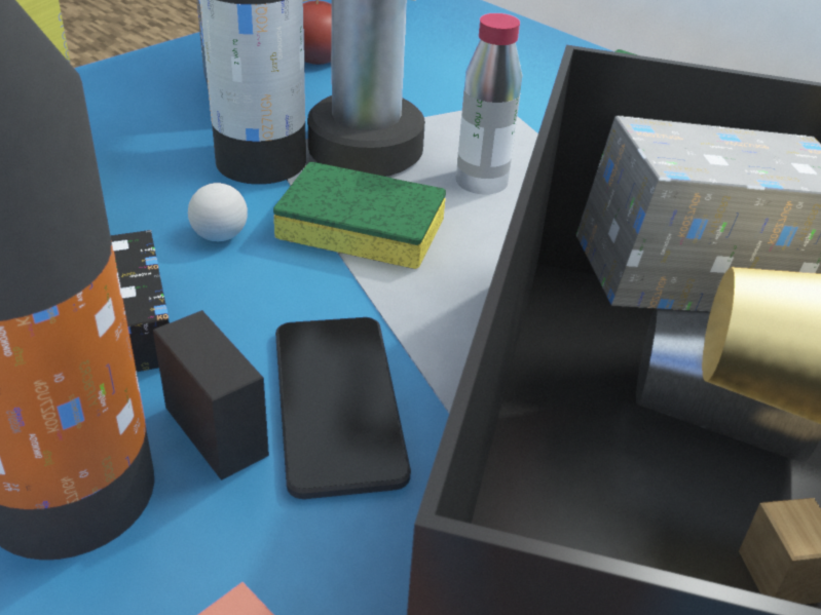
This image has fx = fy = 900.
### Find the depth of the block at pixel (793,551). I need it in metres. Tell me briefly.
Somewhere near 0.421 m.

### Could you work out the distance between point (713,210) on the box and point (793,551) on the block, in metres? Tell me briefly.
Around 0.167 m, point to point.

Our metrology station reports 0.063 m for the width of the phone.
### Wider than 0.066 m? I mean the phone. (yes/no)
no

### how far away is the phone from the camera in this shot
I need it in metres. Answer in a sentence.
That's 0.499 m.

